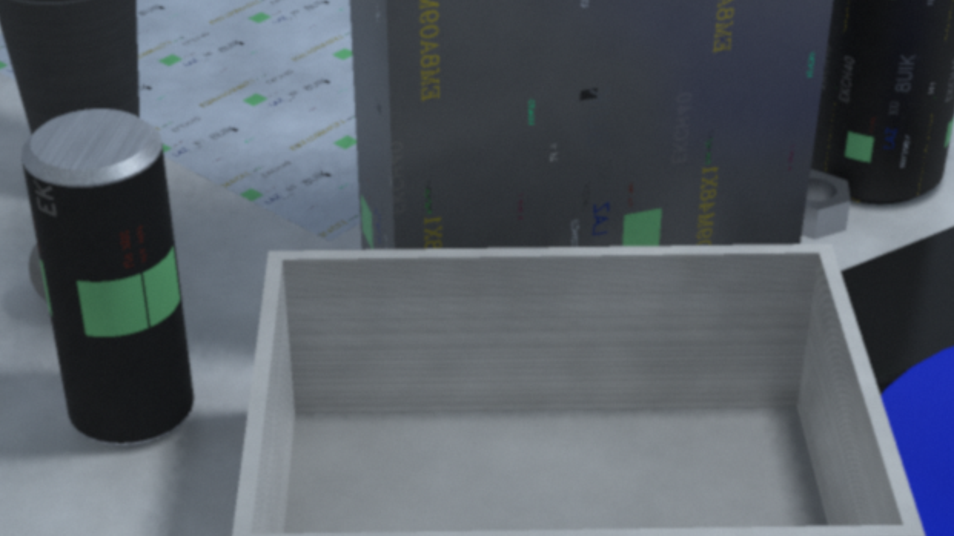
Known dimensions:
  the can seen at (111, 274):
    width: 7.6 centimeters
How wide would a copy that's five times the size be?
38 centimeters
